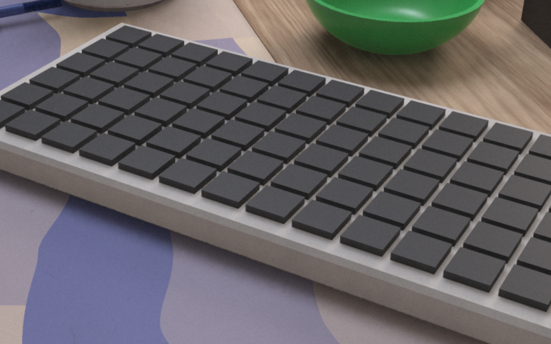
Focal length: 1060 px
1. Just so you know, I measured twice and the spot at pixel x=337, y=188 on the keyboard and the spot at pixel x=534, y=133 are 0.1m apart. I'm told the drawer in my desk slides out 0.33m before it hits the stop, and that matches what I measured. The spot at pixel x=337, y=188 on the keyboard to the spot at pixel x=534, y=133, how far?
0.1m
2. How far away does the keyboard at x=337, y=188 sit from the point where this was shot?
approx. 0.397m
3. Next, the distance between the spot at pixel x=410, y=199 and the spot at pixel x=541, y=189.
approx. 0.05m
